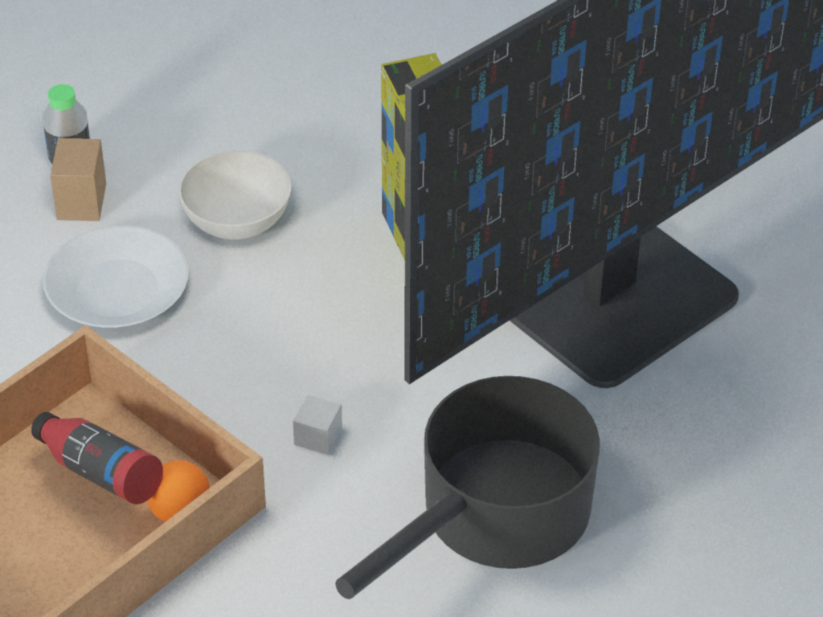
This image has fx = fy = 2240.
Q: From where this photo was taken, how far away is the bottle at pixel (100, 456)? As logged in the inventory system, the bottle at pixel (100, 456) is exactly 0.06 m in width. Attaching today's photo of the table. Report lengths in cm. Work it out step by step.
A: Actual size ~ 6.0 cm (as stated)
Opposite edges: (83, 477), (108, 431)
Size in pixels = sqrt((108 - 83)**2 + (477 - 431)**2) = 52 px
Depth = focal length * actual size / size in pixels = 2240 * 6.0 / 52 = 258.5 cm
